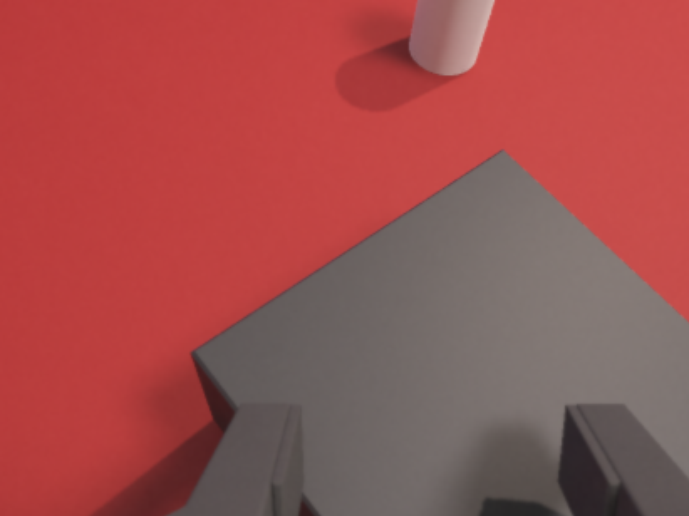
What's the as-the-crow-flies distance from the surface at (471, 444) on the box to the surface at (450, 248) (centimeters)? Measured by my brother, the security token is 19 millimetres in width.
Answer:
About 4.5 cm, straight-line.
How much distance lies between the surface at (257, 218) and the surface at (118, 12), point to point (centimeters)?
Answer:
My estimate is 10.1 cm.
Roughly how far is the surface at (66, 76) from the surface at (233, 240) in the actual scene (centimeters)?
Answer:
They're about 8.5 cm apart.
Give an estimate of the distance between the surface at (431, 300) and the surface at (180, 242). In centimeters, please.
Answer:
Straight line: 8.9 cm.
